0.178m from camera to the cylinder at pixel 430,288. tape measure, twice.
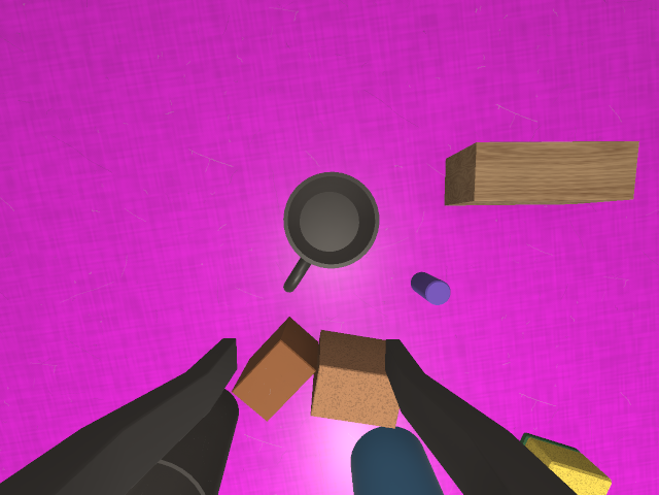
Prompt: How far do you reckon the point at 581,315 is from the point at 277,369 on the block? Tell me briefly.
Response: Straight line: 0.258m.

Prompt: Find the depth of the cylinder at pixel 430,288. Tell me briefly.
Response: I'll go with the given 0.178m.

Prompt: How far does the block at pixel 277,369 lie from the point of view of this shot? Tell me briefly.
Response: The depth is 0.17m.

